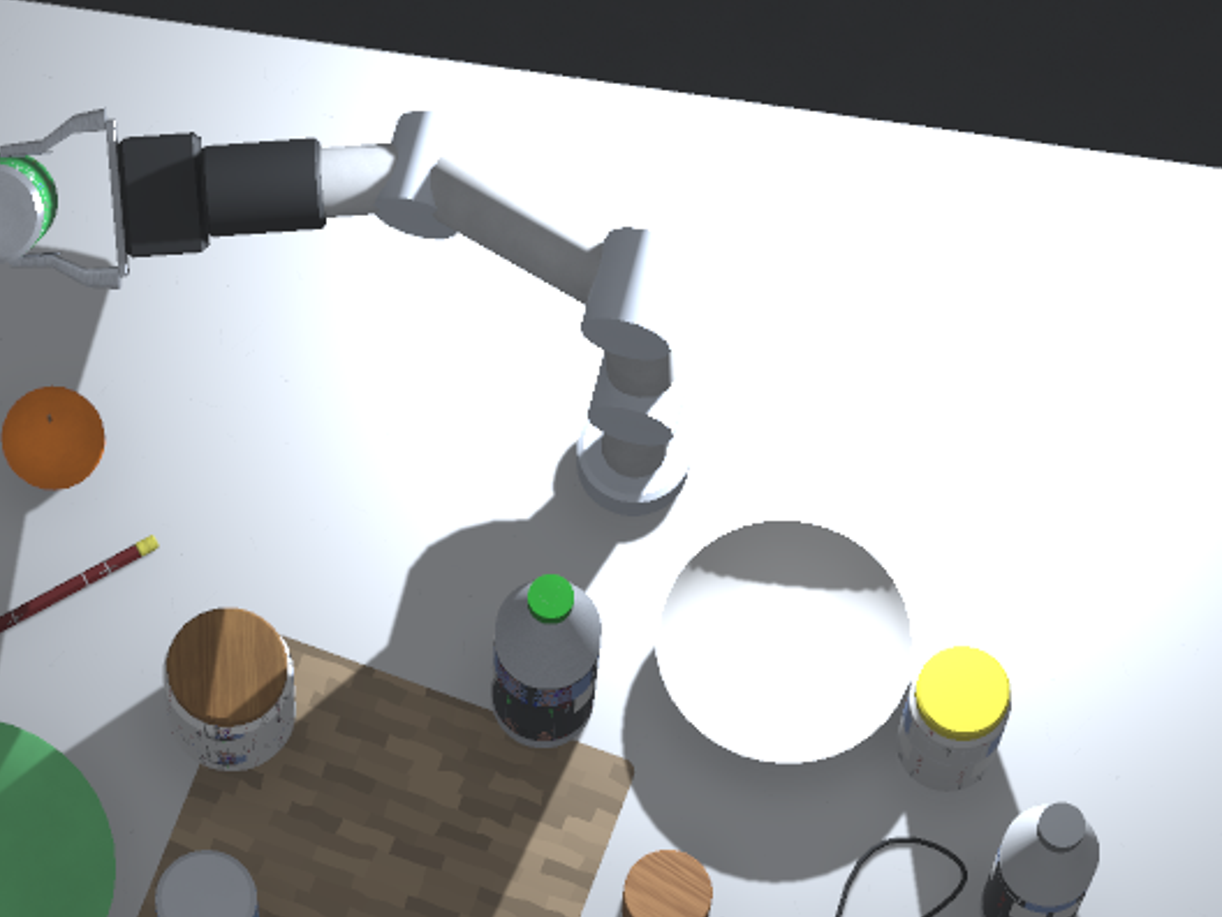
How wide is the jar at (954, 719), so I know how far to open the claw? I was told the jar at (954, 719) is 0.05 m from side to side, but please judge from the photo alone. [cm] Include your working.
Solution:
Distance ≈ 335.6 cm
Edge pixels: (908, 703), (1000, 733)
Apparent size = √((1000 − 908)² + (733 − 703)²) = 97 px
Focal length ≈ 5100 px
Real size = distance × apparent size ÷ focal length = 335.6 × 97 ÷ 5100 = 6.4 cm
